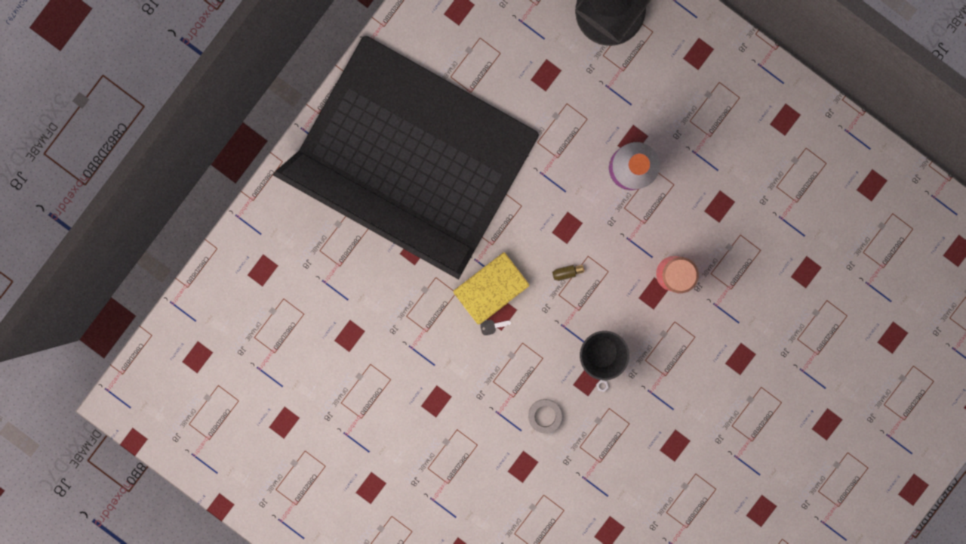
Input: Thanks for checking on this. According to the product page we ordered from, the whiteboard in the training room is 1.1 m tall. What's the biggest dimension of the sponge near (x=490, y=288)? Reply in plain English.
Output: Roughly 0.1 m.
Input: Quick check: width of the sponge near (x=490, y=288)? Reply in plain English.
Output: I'd put it at 0.06 m.
